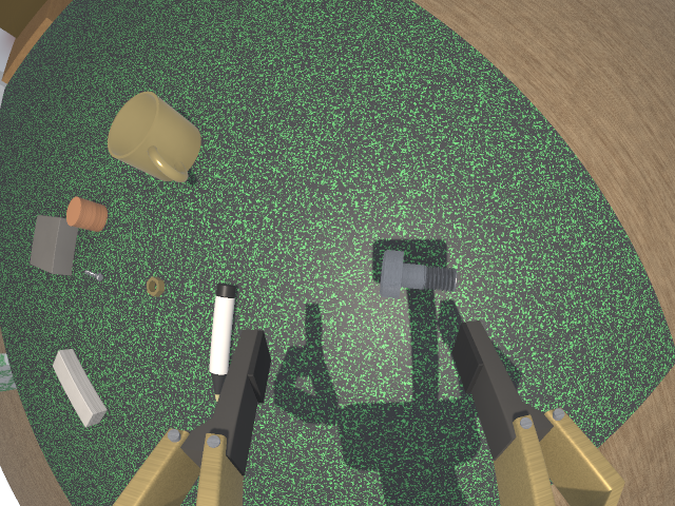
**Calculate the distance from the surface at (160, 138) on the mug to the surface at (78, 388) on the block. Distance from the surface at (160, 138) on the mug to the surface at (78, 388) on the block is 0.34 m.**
It's 0.34 m.

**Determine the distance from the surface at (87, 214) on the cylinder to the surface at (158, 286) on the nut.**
I get 0.148 m.

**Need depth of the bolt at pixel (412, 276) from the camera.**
It's 0.231 m away.

